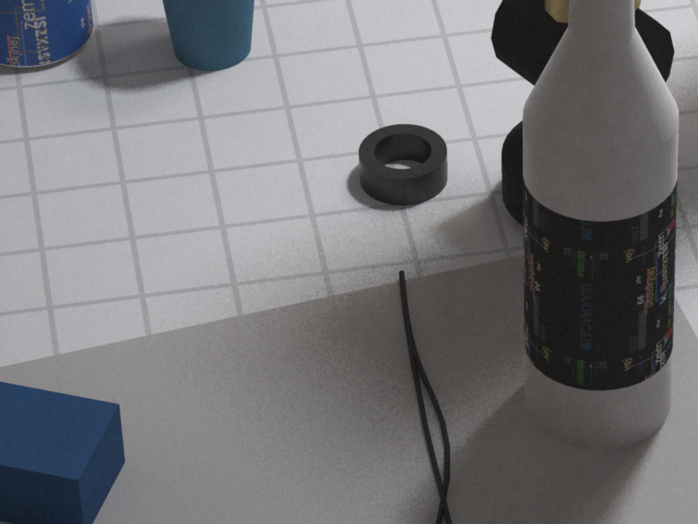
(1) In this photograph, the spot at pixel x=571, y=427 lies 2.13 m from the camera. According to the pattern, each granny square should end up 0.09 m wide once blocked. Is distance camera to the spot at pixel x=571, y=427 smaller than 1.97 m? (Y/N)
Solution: N
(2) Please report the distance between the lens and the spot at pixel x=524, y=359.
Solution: The depth is 2.15 m.
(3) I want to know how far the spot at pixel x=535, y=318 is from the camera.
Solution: The camera is 2.1 m from the spot at pixel x=535, y=318.
